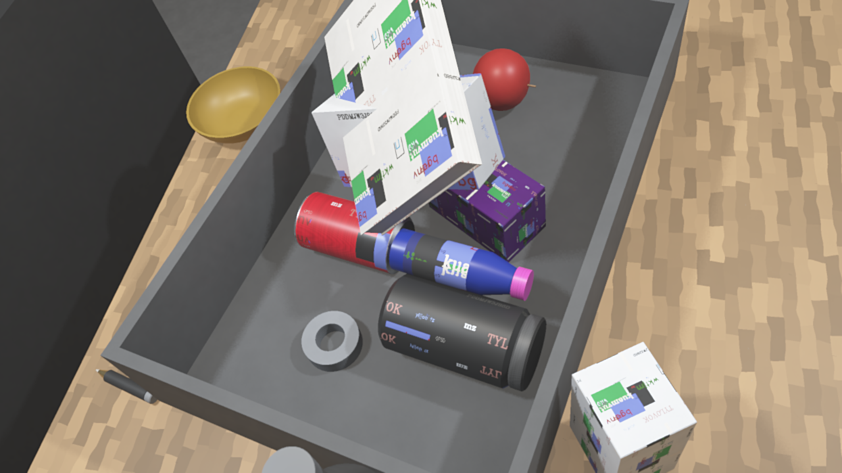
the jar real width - 76 mm
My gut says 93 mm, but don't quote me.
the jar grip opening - 76 mm
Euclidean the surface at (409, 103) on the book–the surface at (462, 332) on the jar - 217 mm
